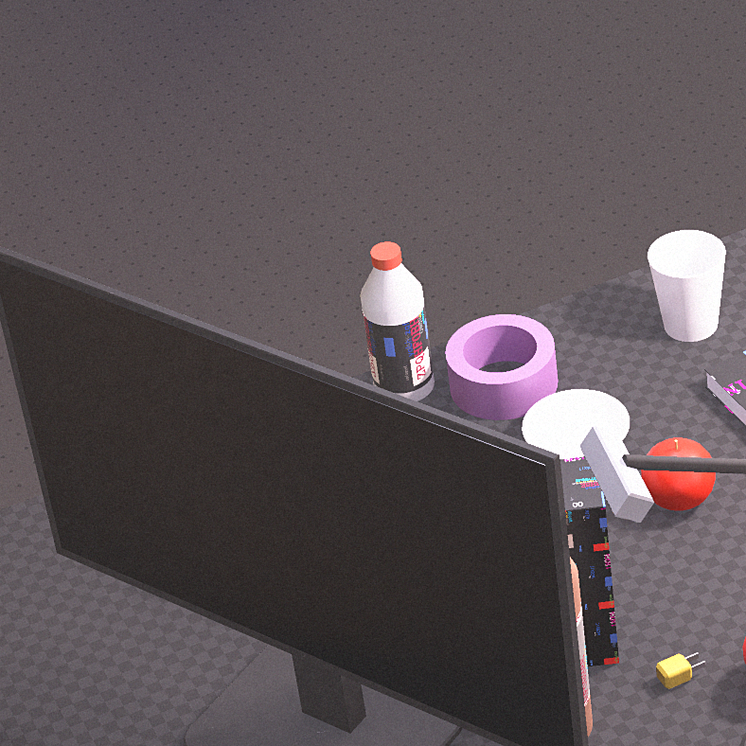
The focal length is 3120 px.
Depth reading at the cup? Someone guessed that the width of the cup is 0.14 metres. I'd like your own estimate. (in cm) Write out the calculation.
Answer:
True size ≈ 6.8 cm
Endpoints: (655, 285), (721, 285)
Size in the image = 721 - 655 = 66 px
Distance from the camera = focal length · true size / size in the image = 3120 · 6.8 / 66 = 321.5 cm
